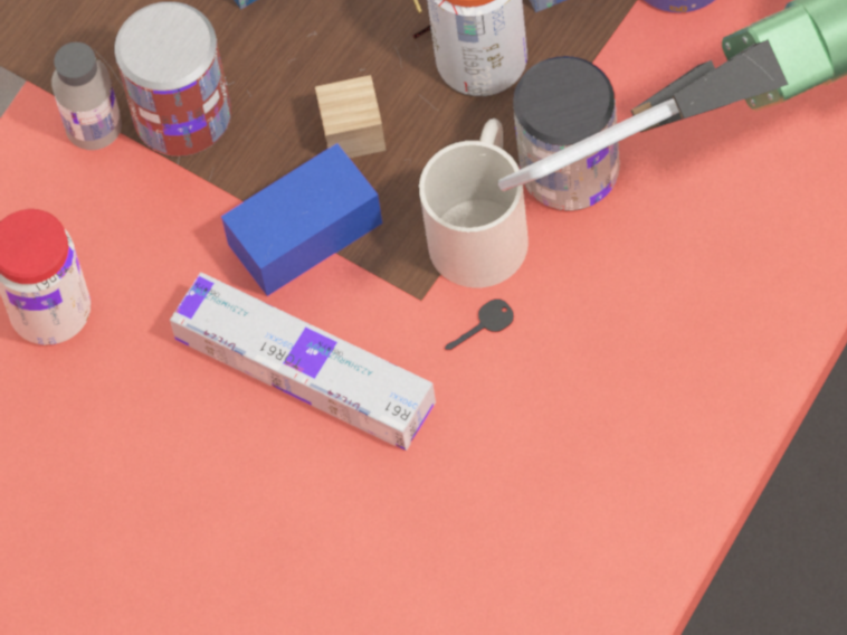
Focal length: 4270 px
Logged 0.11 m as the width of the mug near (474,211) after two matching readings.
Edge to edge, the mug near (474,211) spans 0.11 m.
